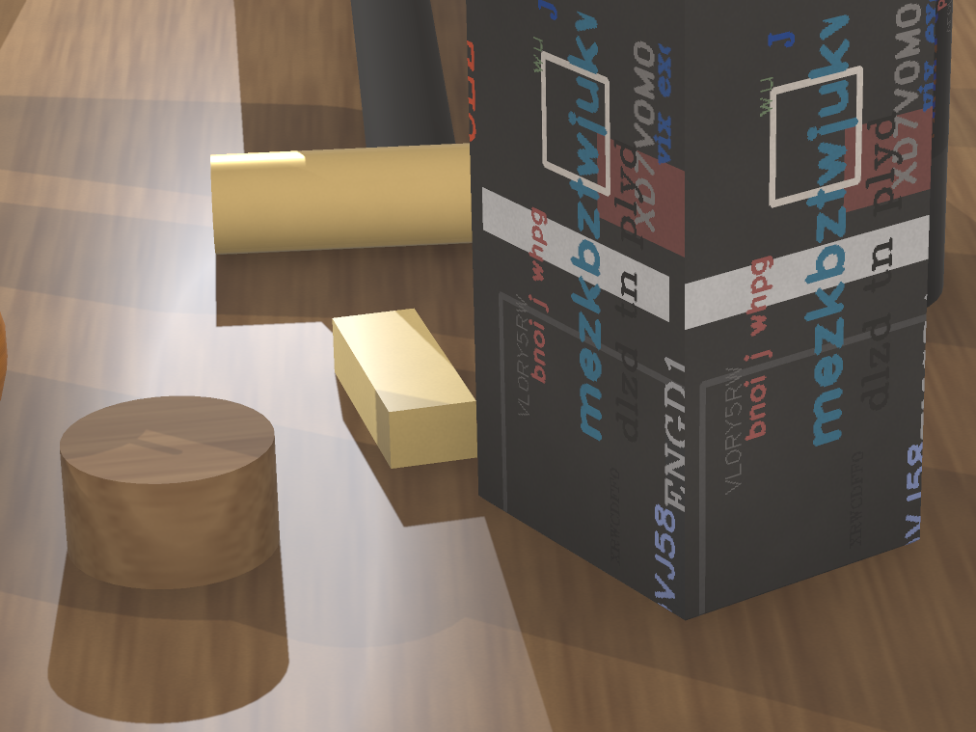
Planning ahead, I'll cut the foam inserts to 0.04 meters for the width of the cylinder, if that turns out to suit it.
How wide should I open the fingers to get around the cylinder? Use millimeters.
46 mm.
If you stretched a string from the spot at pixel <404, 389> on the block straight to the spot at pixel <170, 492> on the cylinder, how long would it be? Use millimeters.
88 mm.
